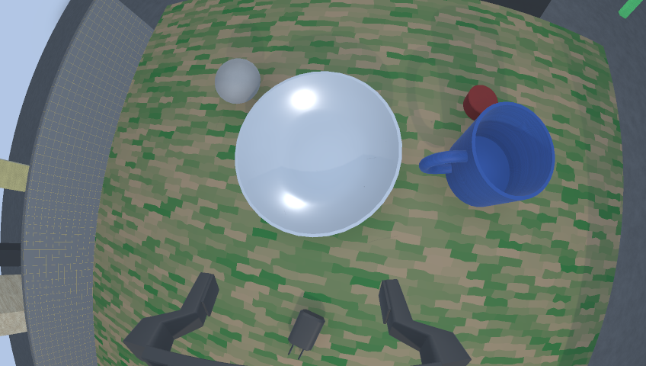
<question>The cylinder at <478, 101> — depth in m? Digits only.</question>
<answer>0.255</answer>
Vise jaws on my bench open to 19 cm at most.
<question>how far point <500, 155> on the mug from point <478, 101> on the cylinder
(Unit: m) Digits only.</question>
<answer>0.066</answer>
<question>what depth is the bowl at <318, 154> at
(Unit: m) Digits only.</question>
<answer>0.302</answer>
